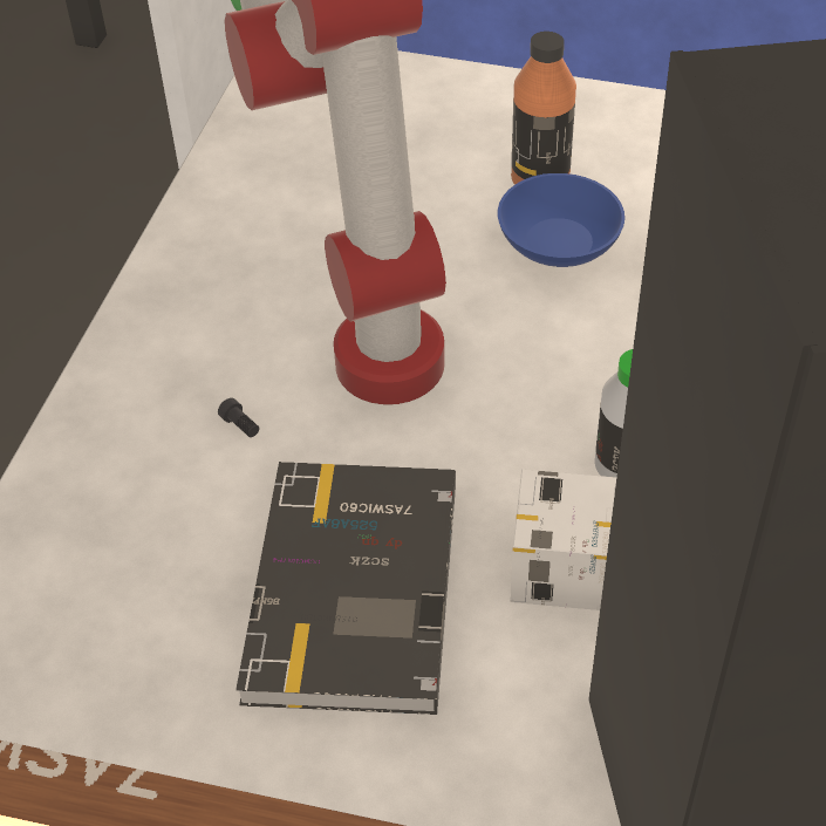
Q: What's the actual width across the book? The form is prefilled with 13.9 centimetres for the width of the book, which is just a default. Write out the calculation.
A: Depth ≈ 104.0 cm
Edge pixels: (256, 580), (445, 595)
Apparent size = √((445 - 256)² + (595 - 580)²) = 190 px
Focal length ≈ 1440 px
Physical size = depth × apparent size / focal length = 104.0 × 190 / 1440 = 13.7 cm
